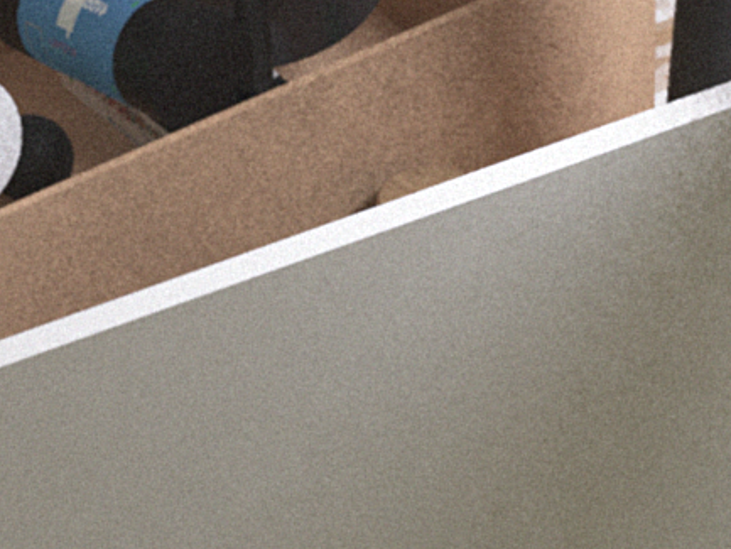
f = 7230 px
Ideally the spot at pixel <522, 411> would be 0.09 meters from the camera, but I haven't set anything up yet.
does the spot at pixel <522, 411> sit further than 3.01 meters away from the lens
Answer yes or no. yes
